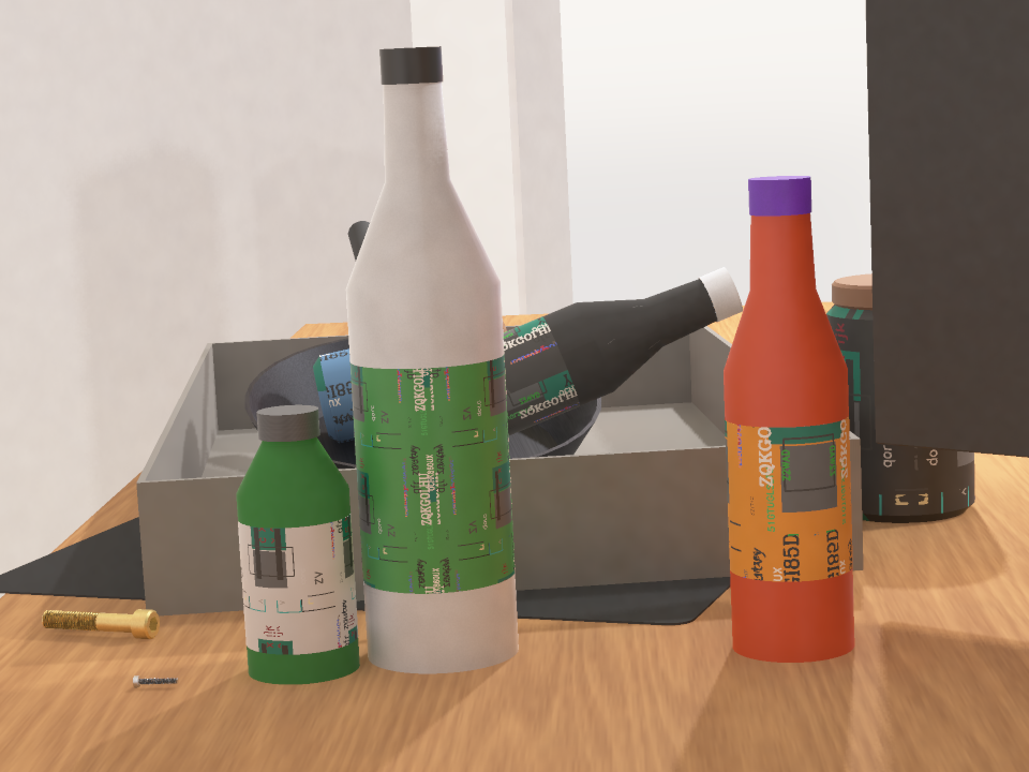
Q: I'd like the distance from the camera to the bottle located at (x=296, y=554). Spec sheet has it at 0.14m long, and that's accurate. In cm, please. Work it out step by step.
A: Actual size = 14.0 cm (from the question)
Edge pixels: (287, 405), (304, 683)
Apparent size = √((304 − 287)² + (683 − 405)²) = 279 px
Focal length ≈ 2180 px
Depth = focal length × actual size ÷ apparent size = 2180 × 14.0 ÷ 279 = 109.4 cm
